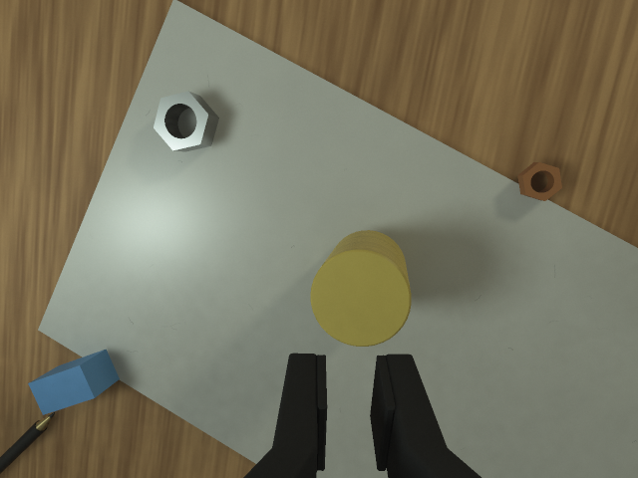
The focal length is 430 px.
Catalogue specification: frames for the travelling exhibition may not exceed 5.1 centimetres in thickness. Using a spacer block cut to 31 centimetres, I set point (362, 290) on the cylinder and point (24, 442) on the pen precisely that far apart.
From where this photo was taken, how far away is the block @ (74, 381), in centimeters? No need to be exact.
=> 29
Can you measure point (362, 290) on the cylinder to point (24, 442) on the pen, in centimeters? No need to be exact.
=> 31
